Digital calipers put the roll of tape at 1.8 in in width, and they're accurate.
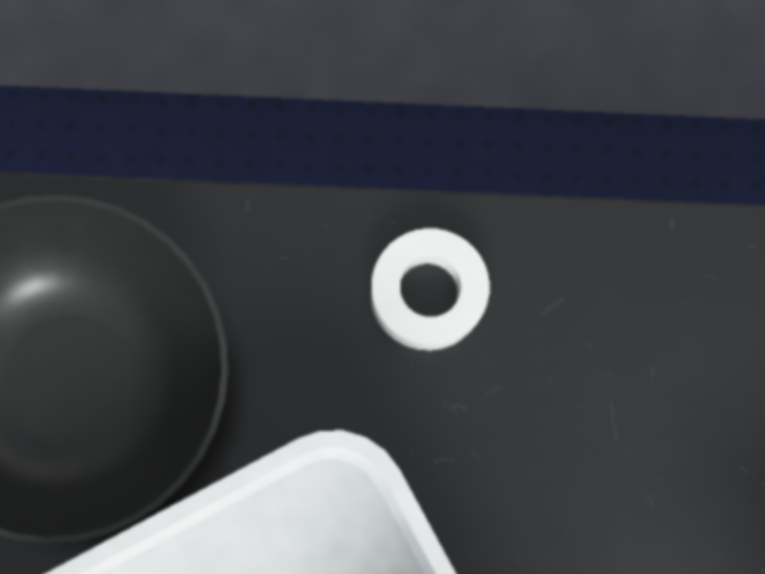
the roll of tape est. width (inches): 1.8
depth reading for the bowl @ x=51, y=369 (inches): 25.4
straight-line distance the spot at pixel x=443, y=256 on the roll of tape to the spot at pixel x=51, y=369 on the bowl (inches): 6.4
